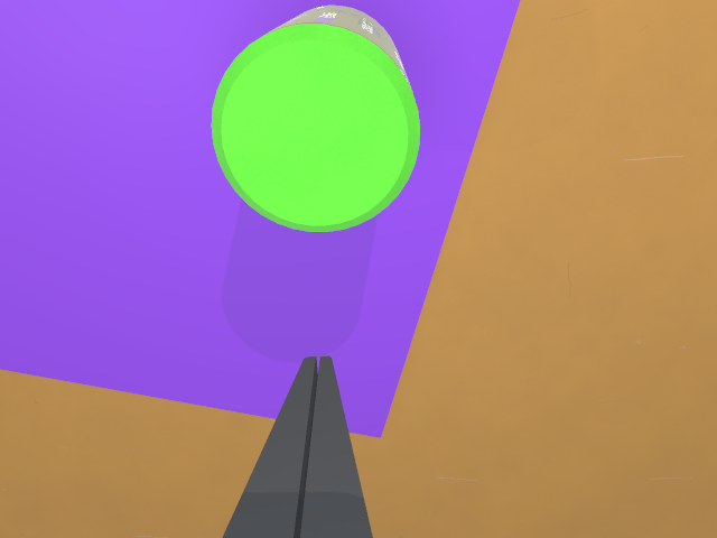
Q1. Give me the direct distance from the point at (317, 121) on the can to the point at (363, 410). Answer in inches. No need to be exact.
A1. 10 inches.

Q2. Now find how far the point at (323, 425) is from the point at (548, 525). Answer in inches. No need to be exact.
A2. 16 inches.

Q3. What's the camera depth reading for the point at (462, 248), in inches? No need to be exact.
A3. 13 inches.

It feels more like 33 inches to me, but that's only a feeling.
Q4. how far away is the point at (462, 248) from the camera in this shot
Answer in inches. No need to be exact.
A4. 13 inches.

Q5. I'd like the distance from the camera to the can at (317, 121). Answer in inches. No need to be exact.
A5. 7 inches.

